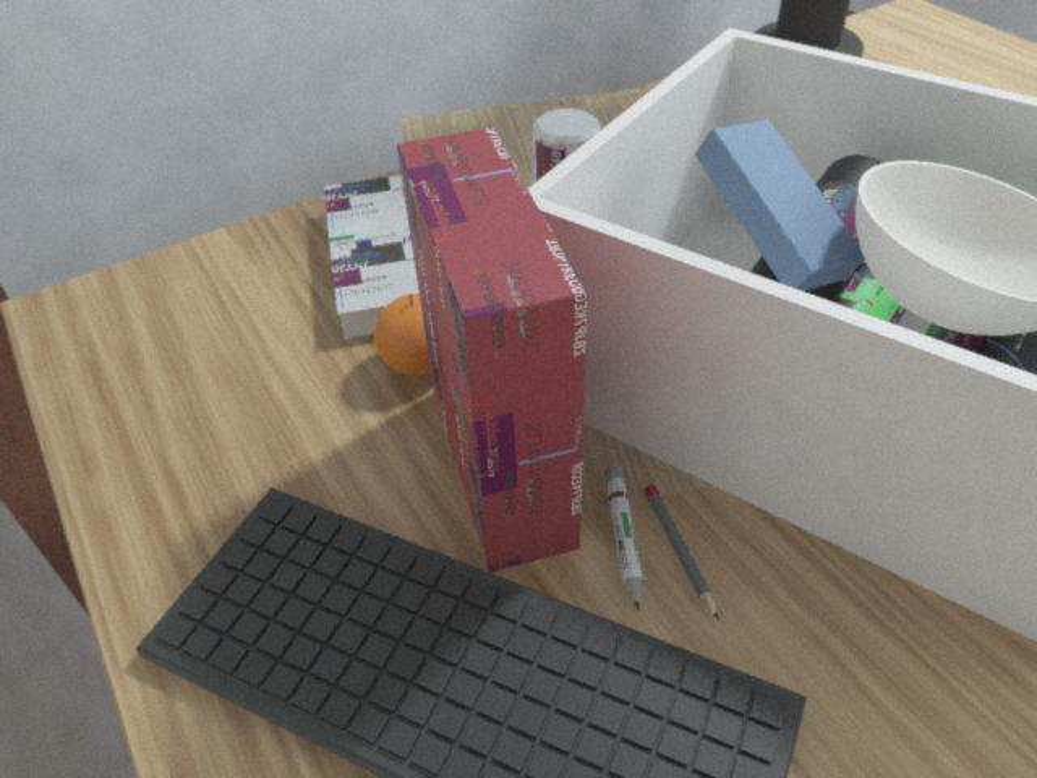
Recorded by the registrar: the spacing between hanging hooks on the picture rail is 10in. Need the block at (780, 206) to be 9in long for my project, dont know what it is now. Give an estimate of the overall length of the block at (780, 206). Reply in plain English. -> 4.9in.
